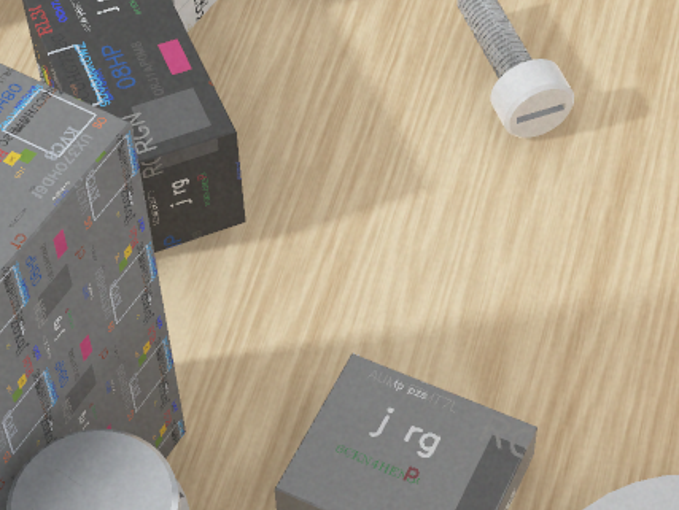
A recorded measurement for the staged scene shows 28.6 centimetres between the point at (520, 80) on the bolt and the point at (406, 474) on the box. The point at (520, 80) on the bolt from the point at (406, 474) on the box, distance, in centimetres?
28.6 centimetres

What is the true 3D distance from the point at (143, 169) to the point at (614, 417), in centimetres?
31 centimetres

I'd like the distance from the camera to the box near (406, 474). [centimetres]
95.3 centimetres

